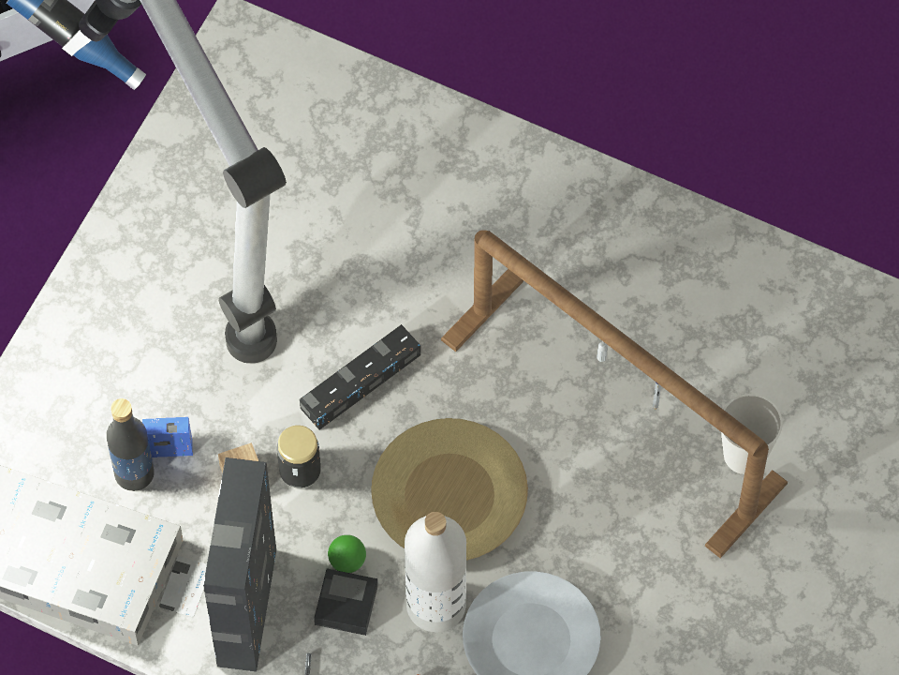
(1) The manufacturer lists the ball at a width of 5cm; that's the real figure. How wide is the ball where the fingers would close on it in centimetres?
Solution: 5 cm.
